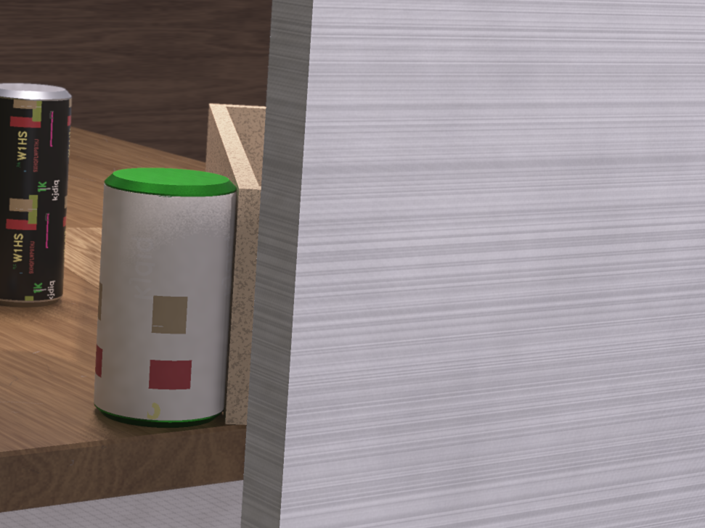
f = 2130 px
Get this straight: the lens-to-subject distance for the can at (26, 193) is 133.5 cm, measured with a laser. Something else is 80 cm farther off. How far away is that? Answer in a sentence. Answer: It works out to 213.5 cm.
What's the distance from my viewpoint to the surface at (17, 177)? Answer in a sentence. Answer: The camera is 133.3 cm from the surface at (17, 177).
